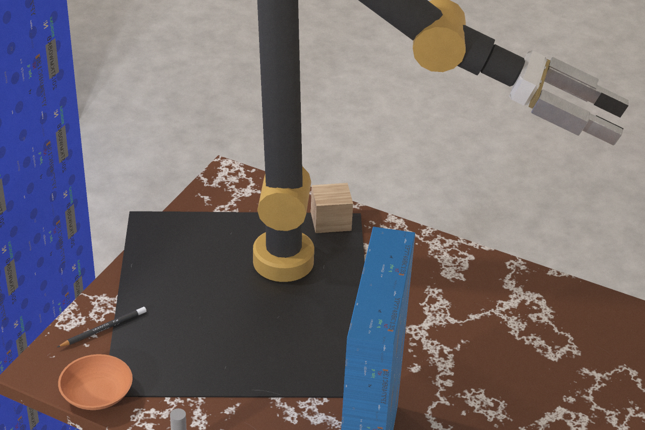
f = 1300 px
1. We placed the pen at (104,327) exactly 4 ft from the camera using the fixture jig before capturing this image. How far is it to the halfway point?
2 ft
